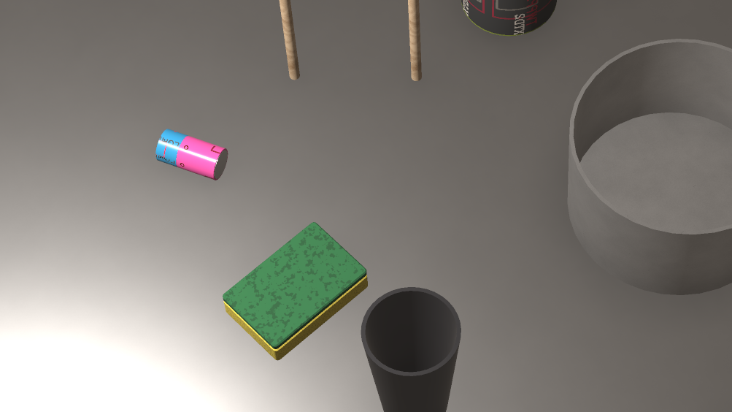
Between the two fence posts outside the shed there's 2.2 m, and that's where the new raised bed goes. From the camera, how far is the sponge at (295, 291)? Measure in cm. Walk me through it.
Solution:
True span ≈ 6.5 cm
Opposite edges: (268, 257), (323, 323)
Apparent span = sqrt((323 - 268)^2 + (323 - 257)^2) = 86 px
Focal length ≈ 2070 px
Distance = focal length * true span / apparent span = 2070 * 6.5 / 86 = 156.5 cm
